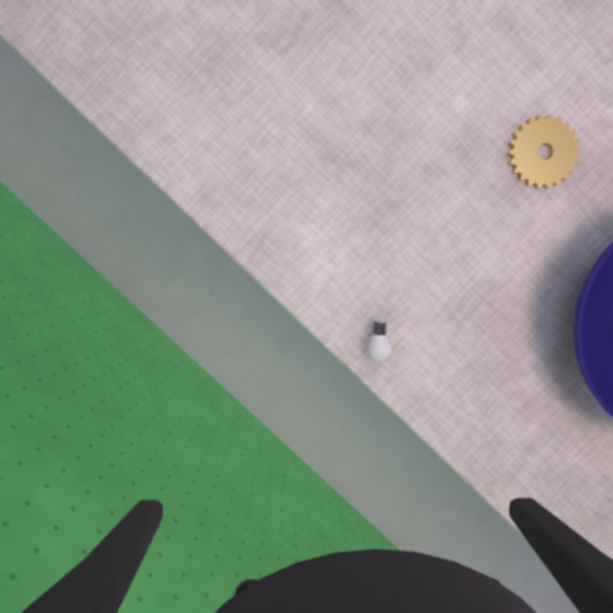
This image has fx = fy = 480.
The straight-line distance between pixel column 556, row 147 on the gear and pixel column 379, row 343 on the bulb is 21.6cm.
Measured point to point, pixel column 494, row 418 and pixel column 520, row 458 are 4.4cm apart.
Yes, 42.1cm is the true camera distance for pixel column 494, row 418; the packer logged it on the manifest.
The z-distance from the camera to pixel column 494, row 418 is 42.1cm.
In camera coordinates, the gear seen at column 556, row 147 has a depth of 39.3cm.
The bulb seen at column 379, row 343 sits 39.4cm from the camera.
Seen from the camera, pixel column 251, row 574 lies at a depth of 62.7cm.
